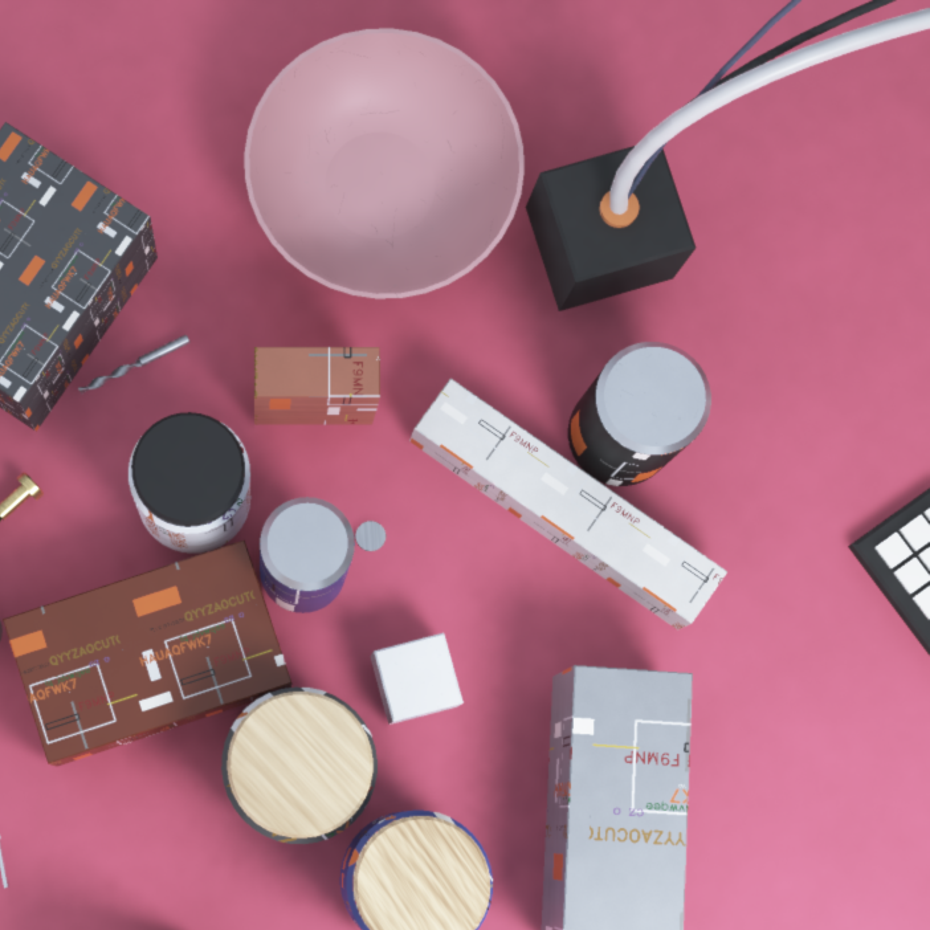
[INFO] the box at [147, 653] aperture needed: 92 millimeters
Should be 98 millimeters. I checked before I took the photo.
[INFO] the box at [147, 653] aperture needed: 98 millimeters
